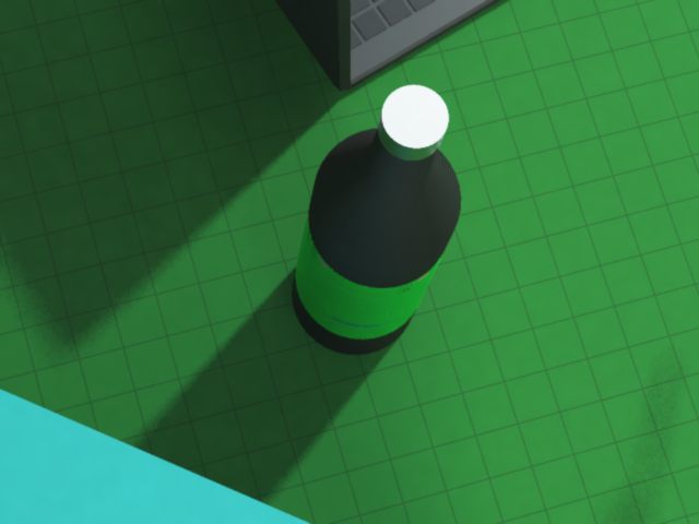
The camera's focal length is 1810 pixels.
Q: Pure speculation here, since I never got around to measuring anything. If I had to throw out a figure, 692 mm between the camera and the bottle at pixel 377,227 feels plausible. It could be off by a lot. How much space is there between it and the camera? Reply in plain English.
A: Somewhere near 886 mm.
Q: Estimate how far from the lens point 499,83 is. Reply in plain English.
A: I'd say 1145 mm.
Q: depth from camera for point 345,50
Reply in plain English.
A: It's roughly 1058 mm from the lens.
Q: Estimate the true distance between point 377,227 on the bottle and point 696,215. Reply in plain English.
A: 319 mm or so.
